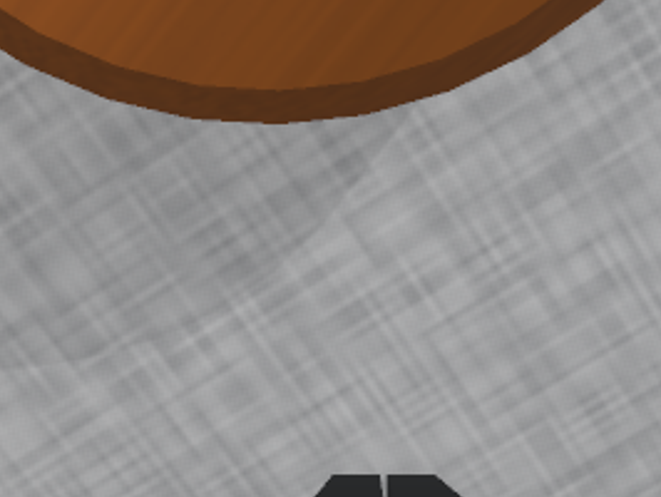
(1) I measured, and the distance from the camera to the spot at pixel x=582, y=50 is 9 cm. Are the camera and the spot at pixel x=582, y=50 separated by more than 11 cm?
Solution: no
